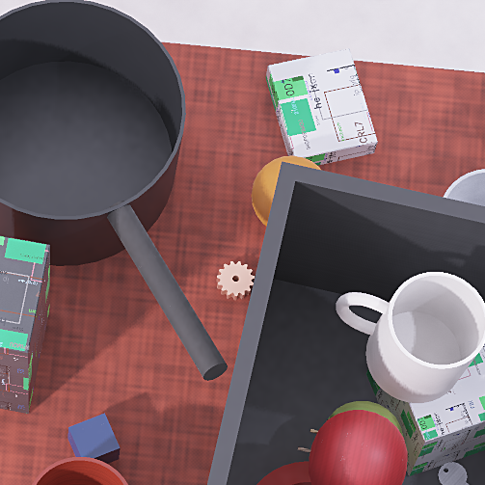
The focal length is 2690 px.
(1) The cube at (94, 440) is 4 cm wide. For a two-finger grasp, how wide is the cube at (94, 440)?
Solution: 4 cm.
